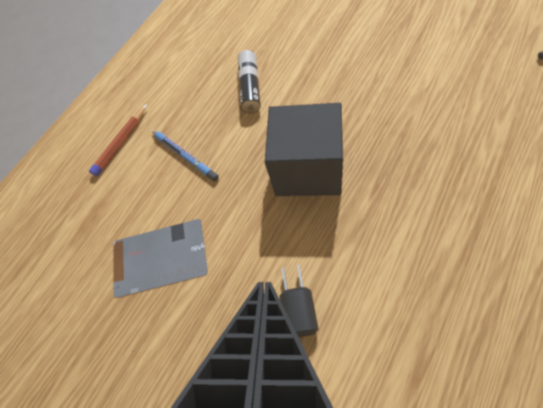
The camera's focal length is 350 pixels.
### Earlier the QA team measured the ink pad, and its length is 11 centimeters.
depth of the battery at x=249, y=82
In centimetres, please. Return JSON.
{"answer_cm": 36.1}

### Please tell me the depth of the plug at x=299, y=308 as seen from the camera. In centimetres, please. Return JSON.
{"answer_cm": 26.1}

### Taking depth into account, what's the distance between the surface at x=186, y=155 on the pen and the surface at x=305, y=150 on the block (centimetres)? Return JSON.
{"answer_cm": 13.8}

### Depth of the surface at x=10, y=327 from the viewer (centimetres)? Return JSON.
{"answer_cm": 31.2}

